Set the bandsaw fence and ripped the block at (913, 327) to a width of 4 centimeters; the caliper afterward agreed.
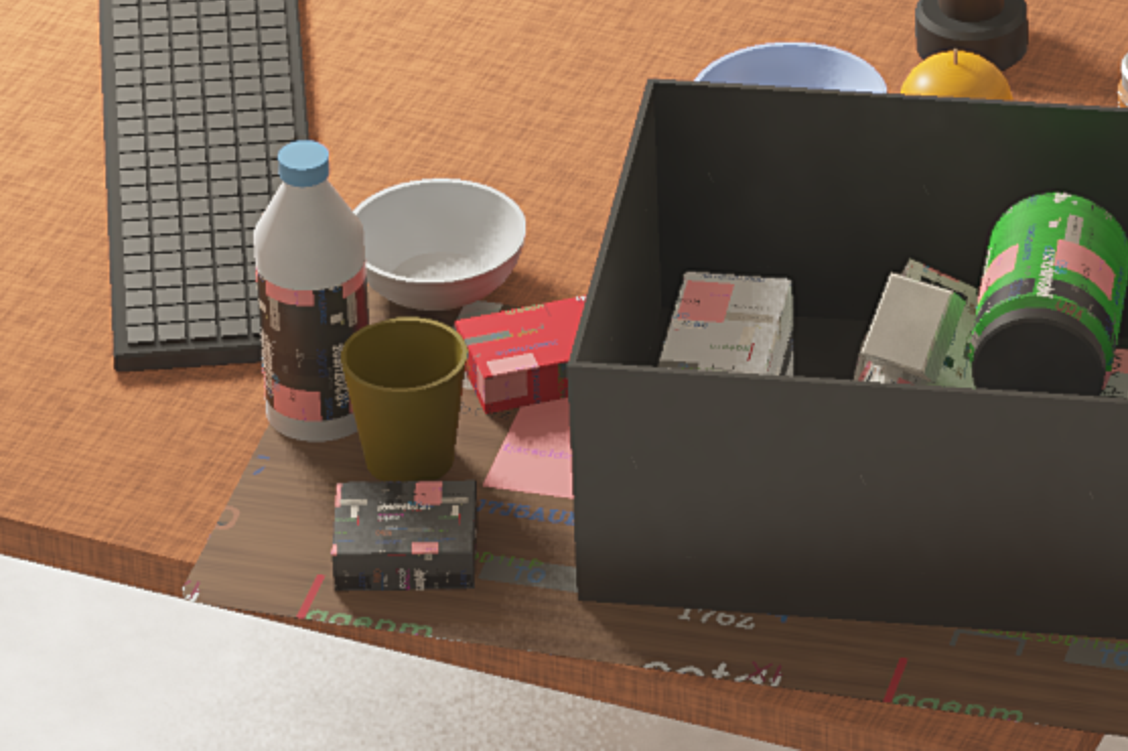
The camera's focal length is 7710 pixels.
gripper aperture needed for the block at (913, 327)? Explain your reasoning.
Physical span = 4.0 cm (given)
No estimate is needed, so the answer is 4.0 cm.
